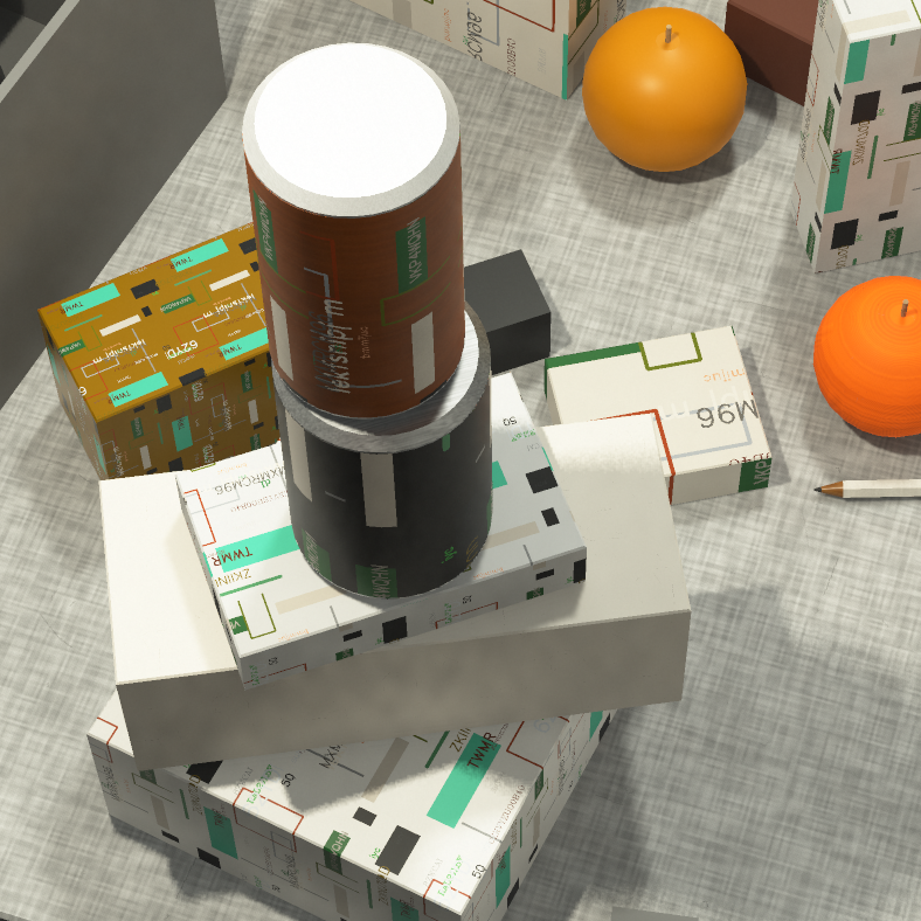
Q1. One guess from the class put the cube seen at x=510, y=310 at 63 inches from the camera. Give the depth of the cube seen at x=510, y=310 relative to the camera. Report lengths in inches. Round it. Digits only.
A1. 52

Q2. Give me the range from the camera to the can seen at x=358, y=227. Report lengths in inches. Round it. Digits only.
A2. 35

